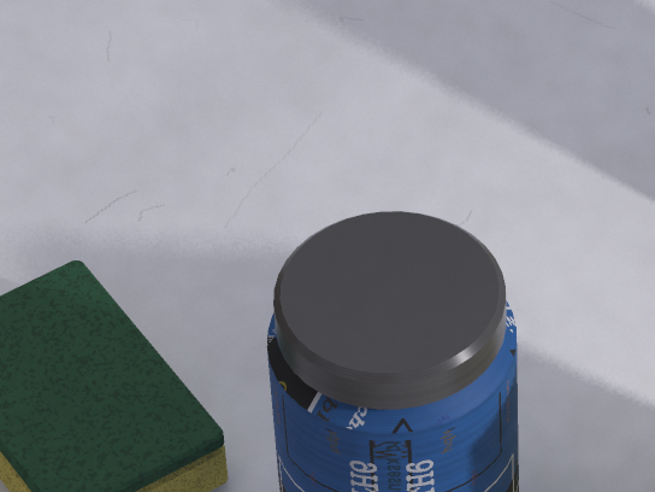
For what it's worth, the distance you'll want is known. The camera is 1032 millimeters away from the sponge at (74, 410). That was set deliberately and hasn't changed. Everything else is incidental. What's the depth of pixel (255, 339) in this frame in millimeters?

1076 millimeters

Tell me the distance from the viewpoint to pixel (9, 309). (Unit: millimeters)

1059 millimeters

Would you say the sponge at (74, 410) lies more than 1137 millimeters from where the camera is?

No

